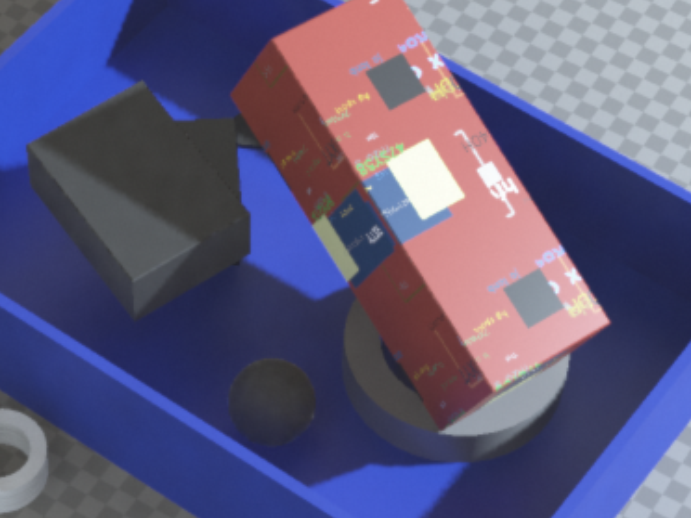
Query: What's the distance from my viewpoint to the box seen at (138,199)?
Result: approx. 1.3 meters
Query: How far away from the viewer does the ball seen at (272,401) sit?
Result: approx. 1.3 meters
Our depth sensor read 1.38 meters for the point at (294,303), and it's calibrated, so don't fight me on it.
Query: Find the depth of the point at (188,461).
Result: approx. 1.27 meters
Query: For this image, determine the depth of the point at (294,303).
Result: 1.38 meters
